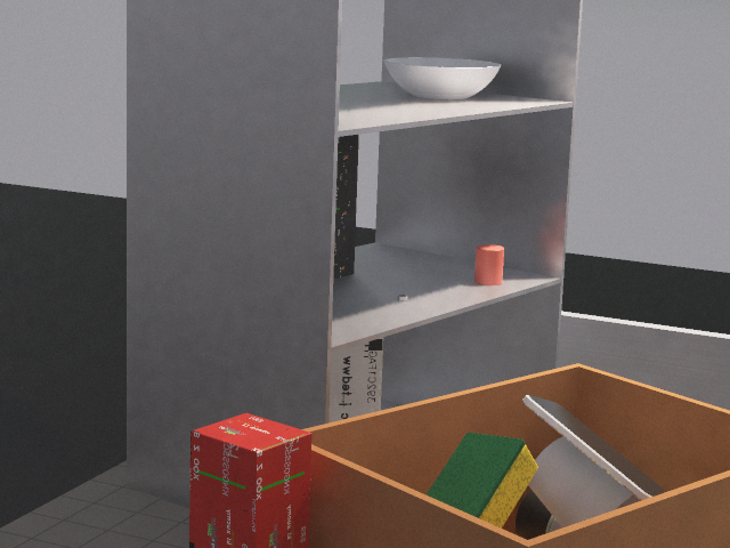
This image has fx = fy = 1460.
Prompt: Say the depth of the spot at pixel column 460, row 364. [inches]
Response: 72.7

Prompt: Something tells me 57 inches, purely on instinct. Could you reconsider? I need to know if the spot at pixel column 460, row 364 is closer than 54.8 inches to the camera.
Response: nope

